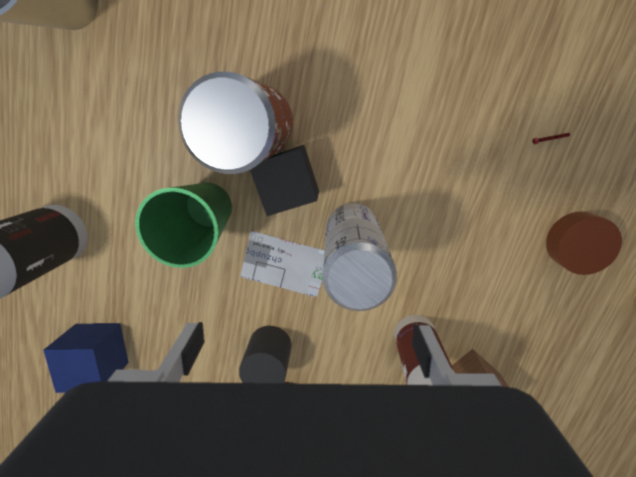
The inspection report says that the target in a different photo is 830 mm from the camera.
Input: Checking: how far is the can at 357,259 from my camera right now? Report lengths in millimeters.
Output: 271
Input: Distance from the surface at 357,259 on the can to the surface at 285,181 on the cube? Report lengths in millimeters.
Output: 112
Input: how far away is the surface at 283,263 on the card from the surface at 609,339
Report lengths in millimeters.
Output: 365
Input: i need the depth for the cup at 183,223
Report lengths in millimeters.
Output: 386
